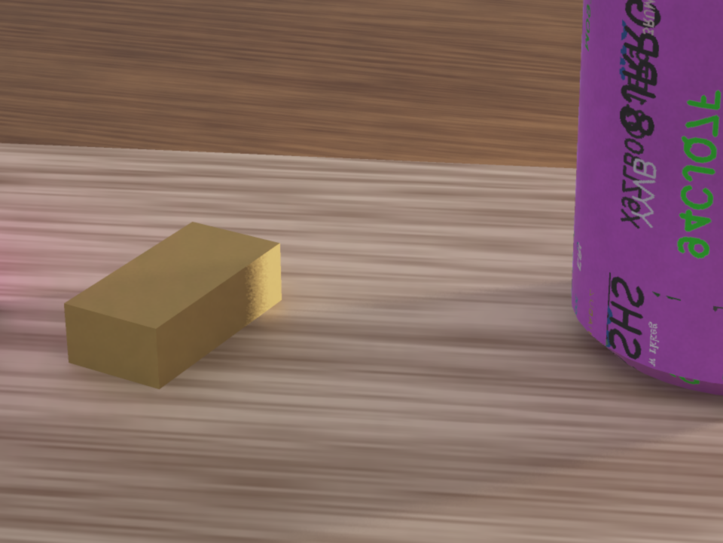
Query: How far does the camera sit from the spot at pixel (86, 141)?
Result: I'd estimate 55 inches.
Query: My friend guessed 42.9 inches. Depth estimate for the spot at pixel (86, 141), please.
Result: The spot at pixel (86, 141) sits about 55 inches away.
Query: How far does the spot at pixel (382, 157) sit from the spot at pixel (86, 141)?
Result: roughly 8.1 inches
